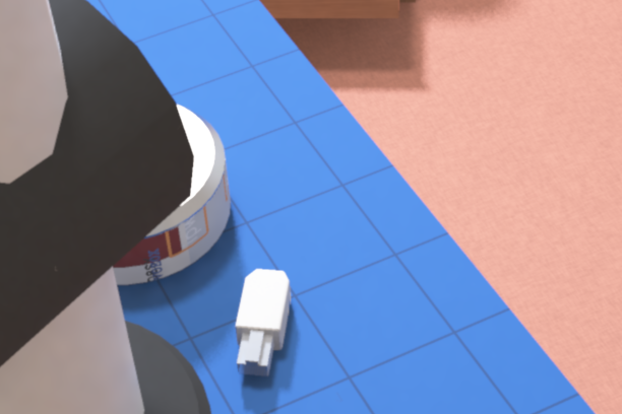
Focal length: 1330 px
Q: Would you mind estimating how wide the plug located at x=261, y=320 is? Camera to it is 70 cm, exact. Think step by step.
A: Distance from the camera = 70.0 cm (given)
Edges: (237, 318), (285, 326)
Size in pixels = √((285 - 237)² + (326 - 318)²) = 49 px
Real size = distance from the camera · size in pixels / focal length = 70.0 · 49 / 1330 = 2.6 cm
